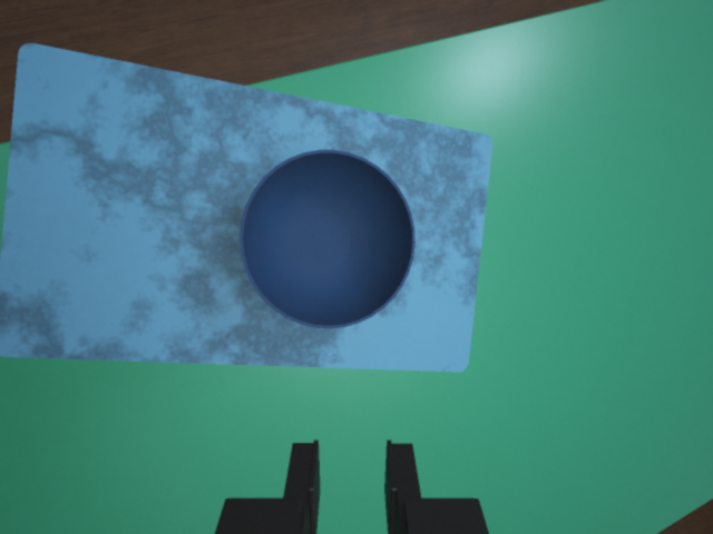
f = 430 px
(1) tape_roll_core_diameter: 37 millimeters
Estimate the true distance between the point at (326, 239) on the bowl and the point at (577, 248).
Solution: 331 millimeters
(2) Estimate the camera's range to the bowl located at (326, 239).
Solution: 461 millimeters
